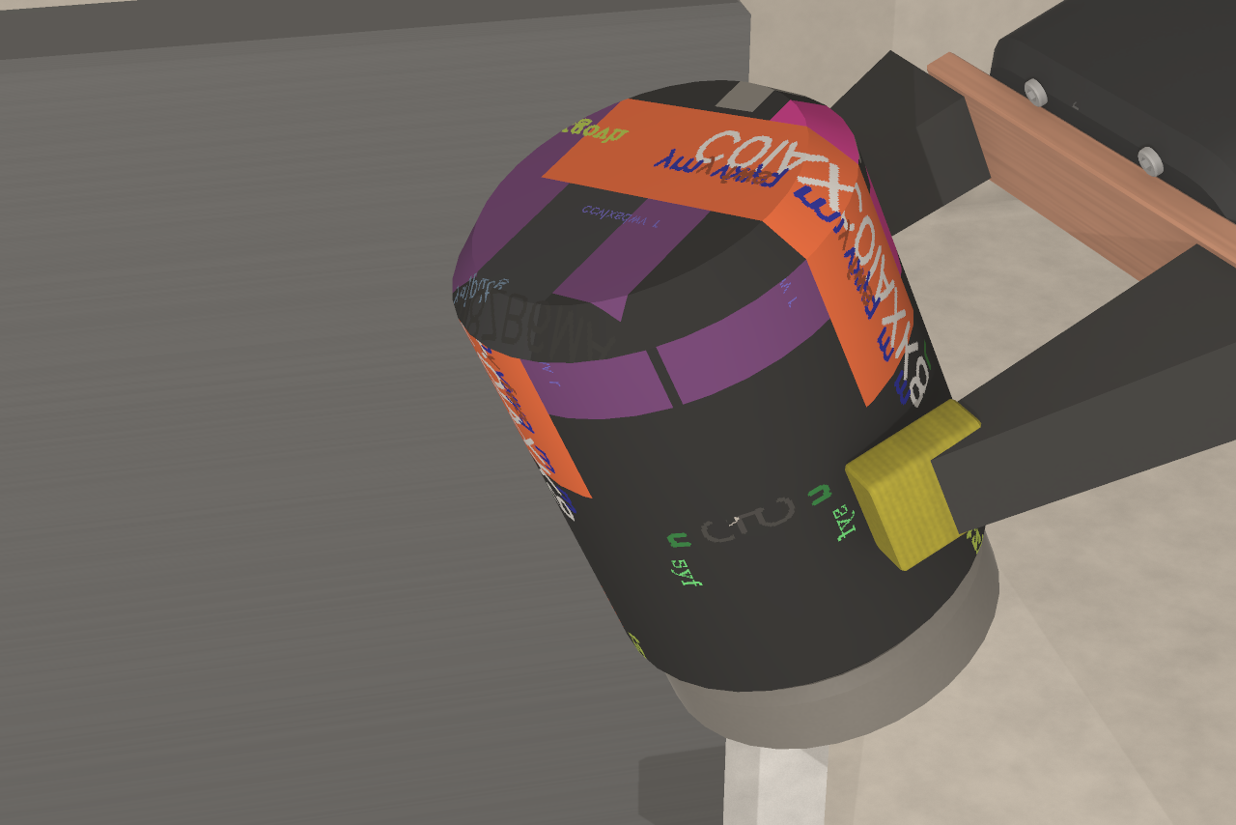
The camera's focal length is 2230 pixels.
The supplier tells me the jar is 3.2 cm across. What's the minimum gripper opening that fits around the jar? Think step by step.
Real size = 3.2 cm (as stated)
So the width is 3.2 cm.
